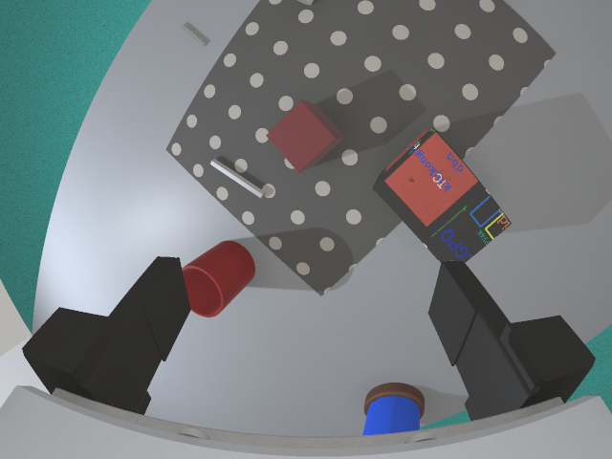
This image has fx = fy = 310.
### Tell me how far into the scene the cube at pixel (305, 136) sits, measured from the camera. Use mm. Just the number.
267

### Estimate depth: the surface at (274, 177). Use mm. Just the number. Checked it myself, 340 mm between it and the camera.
340

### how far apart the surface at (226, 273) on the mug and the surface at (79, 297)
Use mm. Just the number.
538

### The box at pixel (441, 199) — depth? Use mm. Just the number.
215

